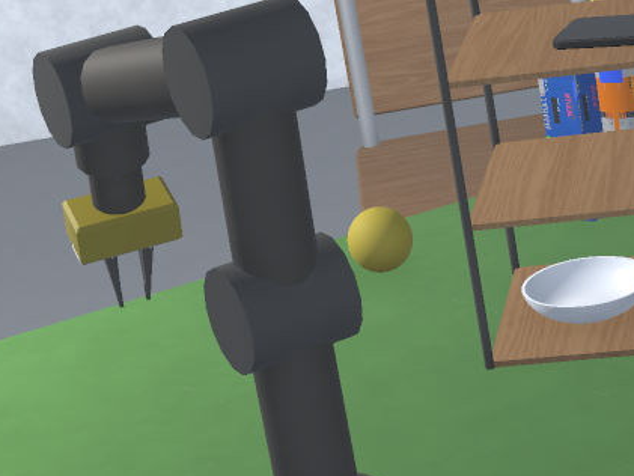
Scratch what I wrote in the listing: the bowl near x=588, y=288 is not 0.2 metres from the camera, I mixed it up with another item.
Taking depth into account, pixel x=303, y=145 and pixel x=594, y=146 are 3.3 metres apart.
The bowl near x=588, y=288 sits 2 metres from the camera.
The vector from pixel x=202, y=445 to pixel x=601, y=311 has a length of 0.4 metres.
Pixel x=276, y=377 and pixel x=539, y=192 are 0.4 metres apart.
